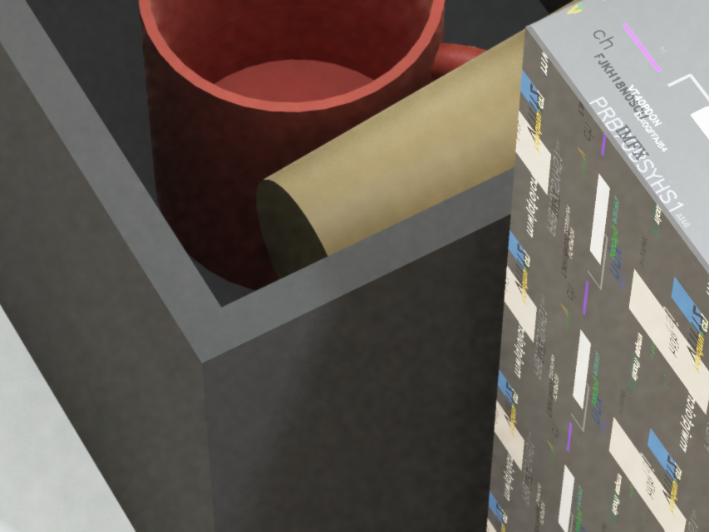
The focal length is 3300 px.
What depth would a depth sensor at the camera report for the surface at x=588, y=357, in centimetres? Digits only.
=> 70.7
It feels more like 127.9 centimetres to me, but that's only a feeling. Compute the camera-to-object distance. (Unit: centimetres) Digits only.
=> 70.7
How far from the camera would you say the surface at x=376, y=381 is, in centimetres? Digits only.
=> 79.1
